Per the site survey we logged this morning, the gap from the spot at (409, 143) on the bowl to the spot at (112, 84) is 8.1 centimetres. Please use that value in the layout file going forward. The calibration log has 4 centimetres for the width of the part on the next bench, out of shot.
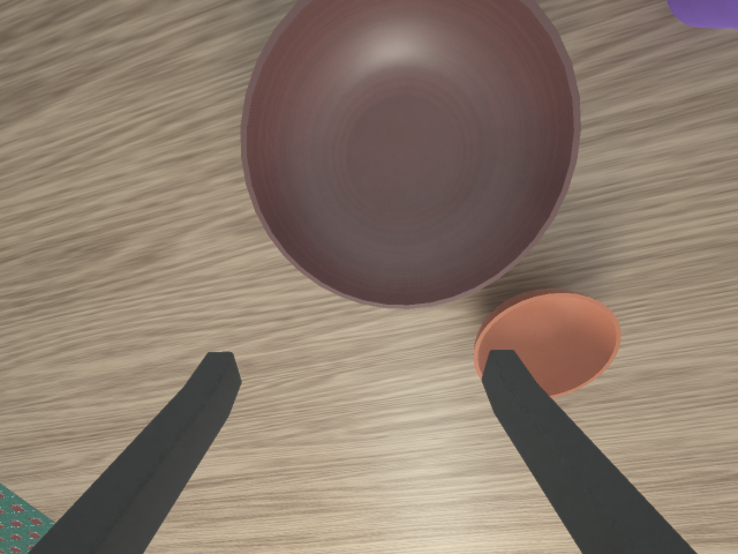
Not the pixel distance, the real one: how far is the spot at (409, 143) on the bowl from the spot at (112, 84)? 8.1 centimetres.
